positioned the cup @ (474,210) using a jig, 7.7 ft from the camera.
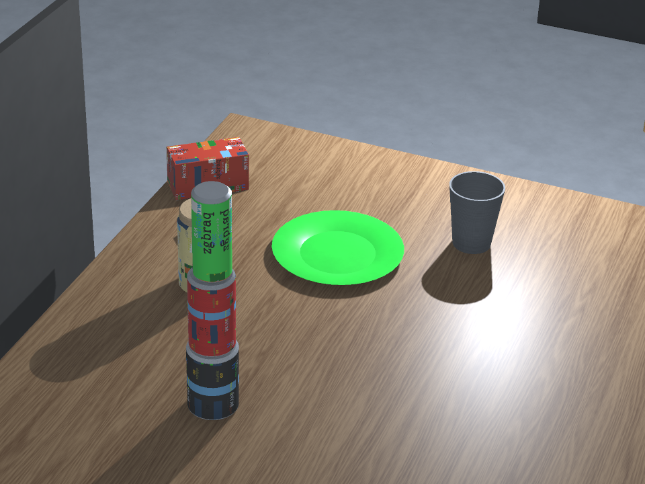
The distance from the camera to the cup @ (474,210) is 7.7 ft.
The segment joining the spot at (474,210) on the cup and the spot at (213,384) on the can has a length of 1.8 ft.
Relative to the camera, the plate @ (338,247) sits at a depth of 7.9 ft.
